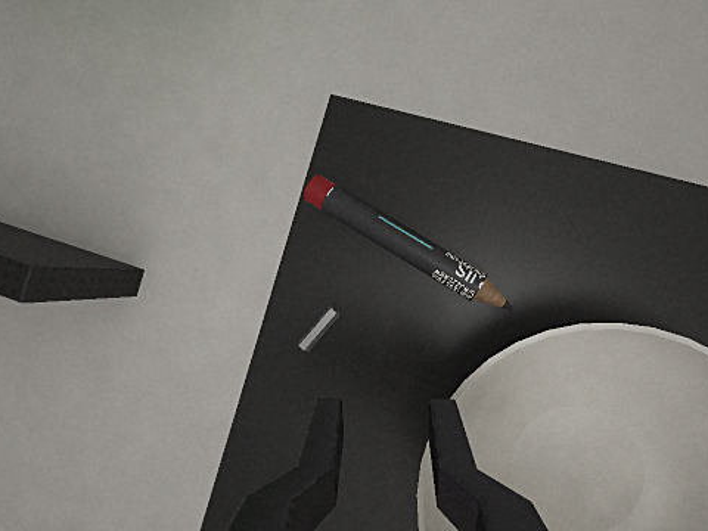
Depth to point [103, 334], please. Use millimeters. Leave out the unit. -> 1372
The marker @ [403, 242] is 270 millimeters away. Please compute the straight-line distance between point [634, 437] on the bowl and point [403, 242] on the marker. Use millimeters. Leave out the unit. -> 188
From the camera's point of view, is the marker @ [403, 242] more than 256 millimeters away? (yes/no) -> Yes.
